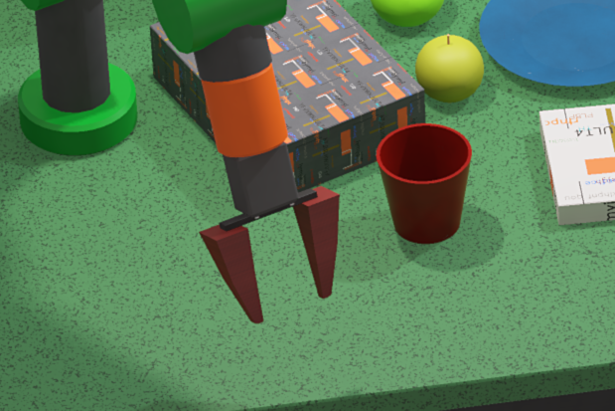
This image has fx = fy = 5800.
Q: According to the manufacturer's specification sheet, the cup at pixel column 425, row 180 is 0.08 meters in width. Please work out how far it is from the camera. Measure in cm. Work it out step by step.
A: Physical span ≈ 8.0 cm (given)
Opposite edges: (384, 183), (466, 183)
Apparent span = 466 - 384 = 82 px
Depth = focal length × physical span / apparent span = 5800 × 8.0 / 82 = 565.9 cm
